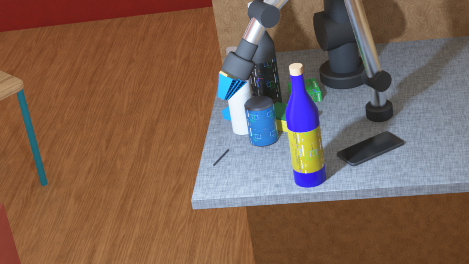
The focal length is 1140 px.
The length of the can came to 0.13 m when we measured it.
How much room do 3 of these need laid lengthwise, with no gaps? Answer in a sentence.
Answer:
Going by the figure you gave, it's 0.39 m.
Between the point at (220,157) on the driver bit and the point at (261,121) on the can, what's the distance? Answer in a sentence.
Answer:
Measured point to point, the point at (220,157) on the driver bit and the point at (261,121) on the can are 0.14 m apart.
